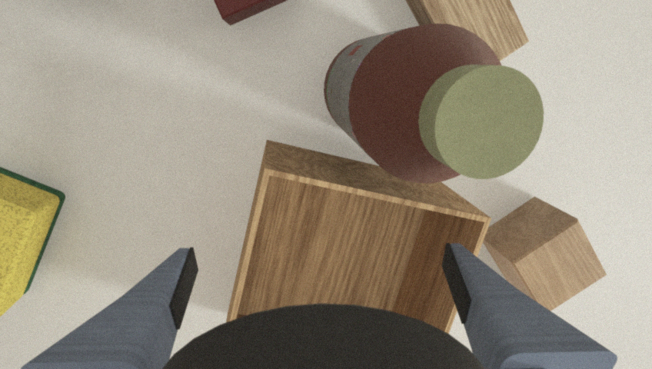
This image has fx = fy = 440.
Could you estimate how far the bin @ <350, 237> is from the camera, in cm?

26.8 centimetres

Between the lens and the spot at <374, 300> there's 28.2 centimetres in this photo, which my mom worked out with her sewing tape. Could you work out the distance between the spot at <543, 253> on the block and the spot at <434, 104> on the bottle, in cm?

16.6 centimetres

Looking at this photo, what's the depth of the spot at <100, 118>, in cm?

23.4 centimetres

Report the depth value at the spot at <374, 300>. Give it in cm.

28.2 centimetres

